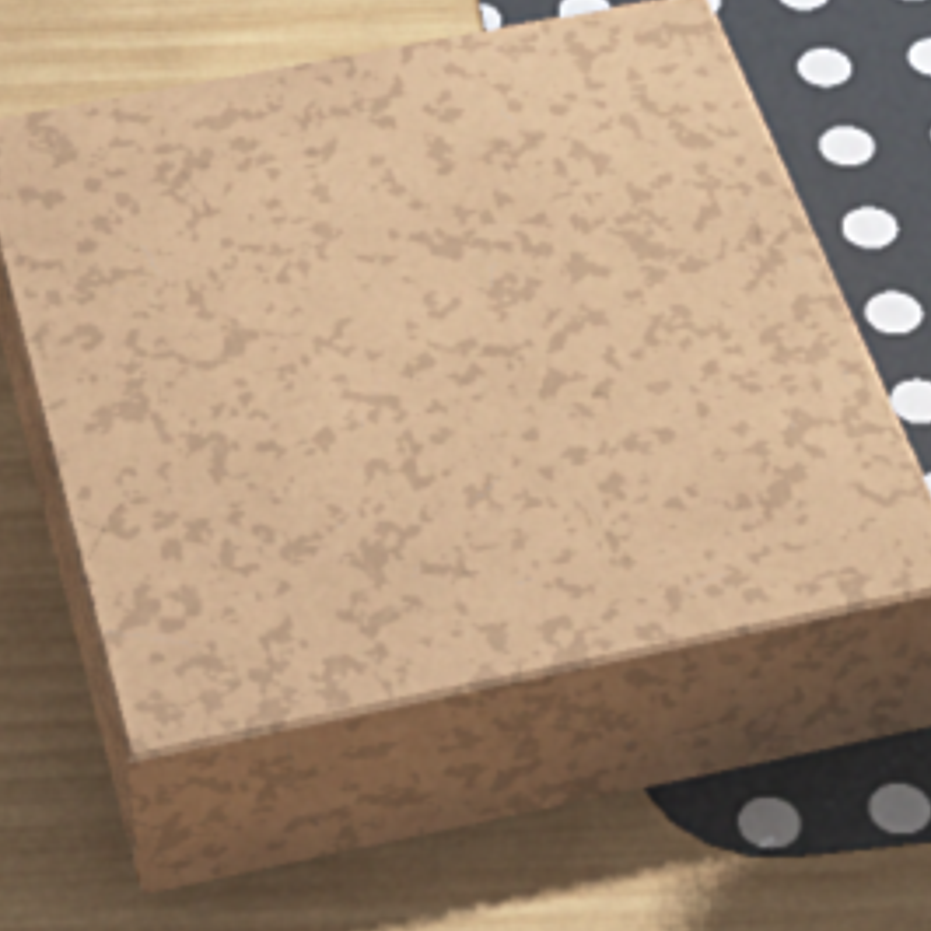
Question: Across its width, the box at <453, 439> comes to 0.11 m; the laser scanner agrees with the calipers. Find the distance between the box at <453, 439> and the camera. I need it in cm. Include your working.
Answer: True size = 11.0 cm (as stated)
Opposite edges: (46, 511), (860, 337)
Size in the image = √((860 - 46)² + (511 - 337)²) = 832 px
Focal length ≈ 3830 px
Depth = focal length × true size / size in the image = 3830 × 11.0 / 832 = 50.6 cm
